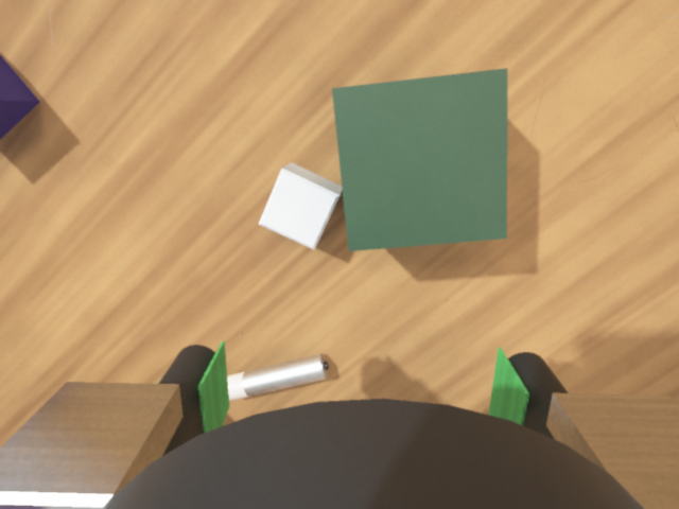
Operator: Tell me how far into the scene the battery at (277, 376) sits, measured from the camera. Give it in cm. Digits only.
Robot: 18.5
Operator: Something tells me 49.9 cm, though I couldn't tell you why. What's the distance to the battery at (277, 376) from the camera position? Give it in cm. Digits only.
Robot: 18.5
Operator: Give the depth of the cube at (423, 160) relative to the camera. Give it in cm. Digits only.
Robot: 12.2
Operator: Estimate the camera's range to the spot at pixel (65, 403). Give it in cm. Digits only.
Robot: 7.7
